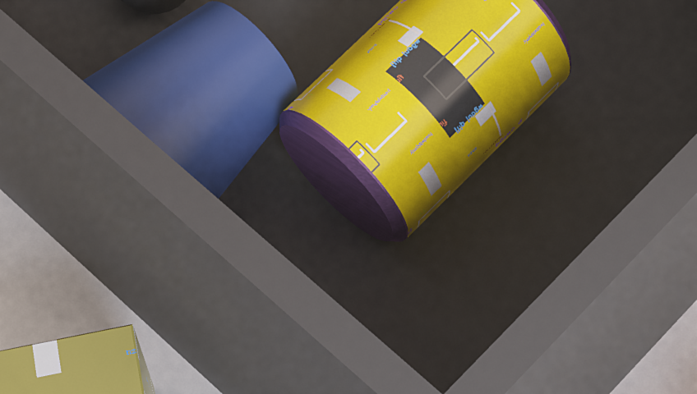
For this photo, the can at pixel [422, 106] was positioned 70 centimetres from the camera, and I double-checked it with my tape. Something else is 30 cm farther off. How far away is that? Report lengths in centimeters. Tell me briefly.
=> That would be 100 cm.
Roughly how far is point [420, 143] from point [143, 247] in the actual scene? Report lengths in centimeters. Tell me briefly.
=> 12.6 cm
